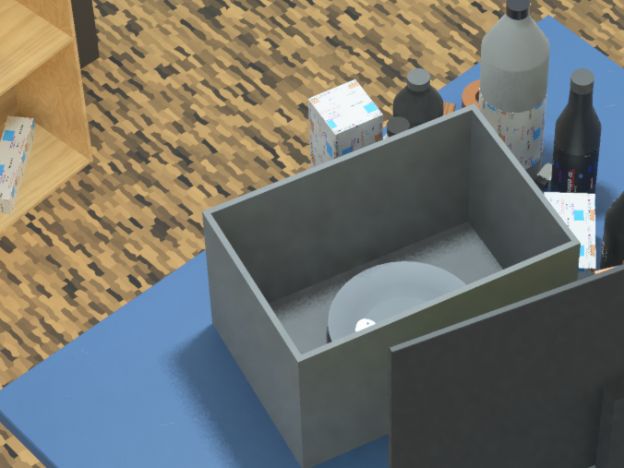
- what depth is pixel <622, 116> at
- 3.3m.
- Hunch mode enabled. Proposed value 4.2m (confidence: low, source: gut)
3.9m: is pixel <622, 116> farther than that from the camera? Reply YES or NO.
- NO.
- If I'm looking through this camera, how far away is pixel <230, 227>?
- 3m.
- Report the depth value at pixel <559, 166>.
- 3.2m.
